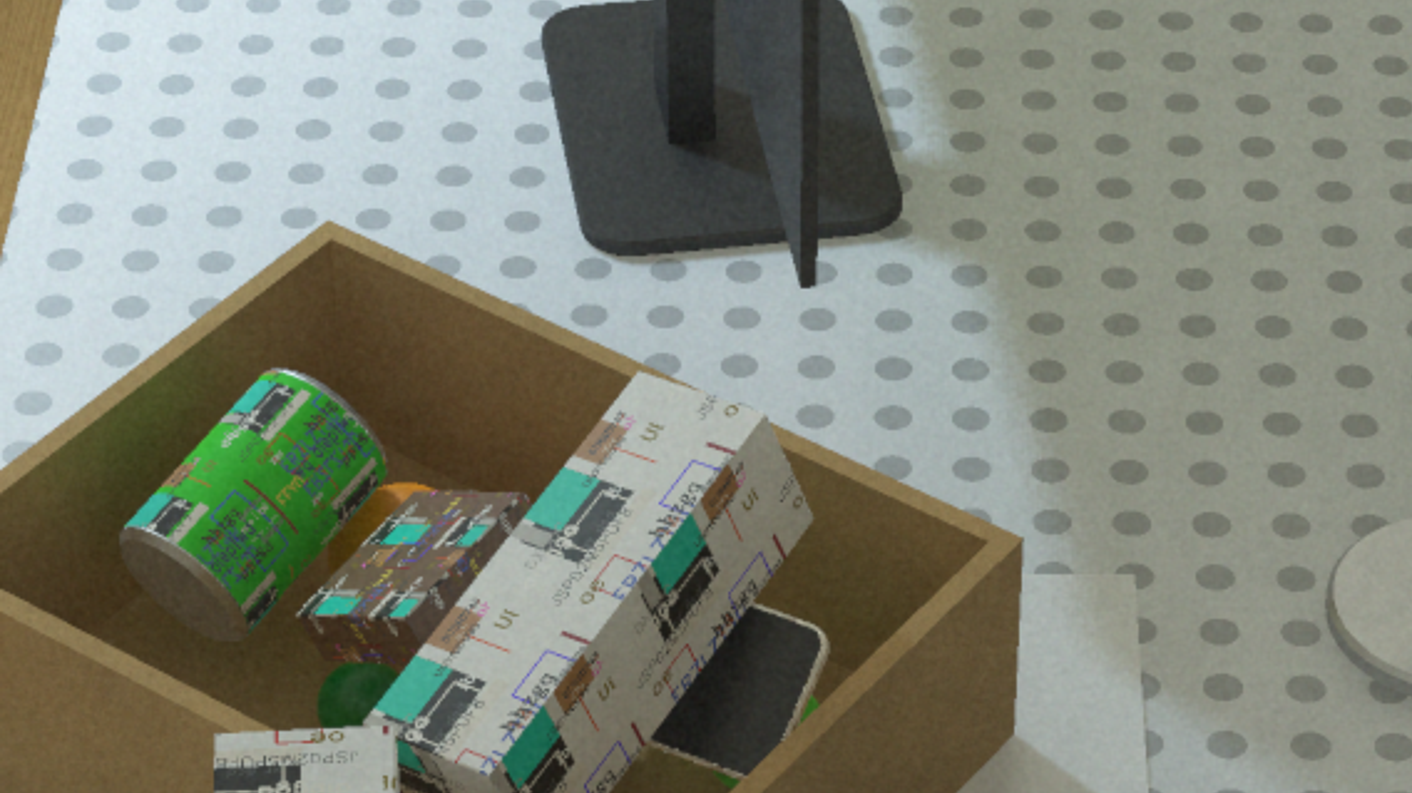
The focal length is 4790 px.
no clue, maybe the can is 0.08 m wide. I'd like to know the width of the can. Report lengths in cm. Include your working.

Distance ≈ 216.9 cm
Edge pixels: (194, 450), (313, 558)
Size in the image = sqrt((313 - 194)^2 + (558 - 450)^2) = 161 px
True size = distance * size in the image / focal length = 216.9 * 161 / 4790 = 7.3 cm
